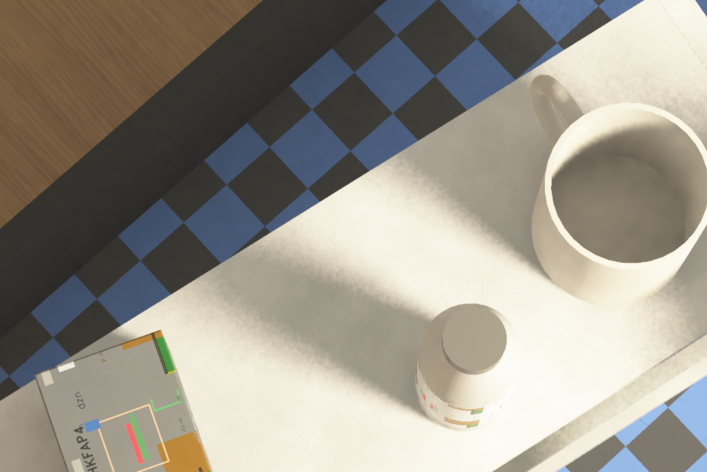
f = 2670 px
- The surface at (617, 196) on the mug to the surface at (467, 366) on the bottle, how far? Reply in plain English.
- I get 0.7 feet.
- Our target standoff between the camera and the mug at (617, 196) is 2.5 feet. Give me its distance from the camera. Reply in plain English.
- It's about 4.6 feet away.
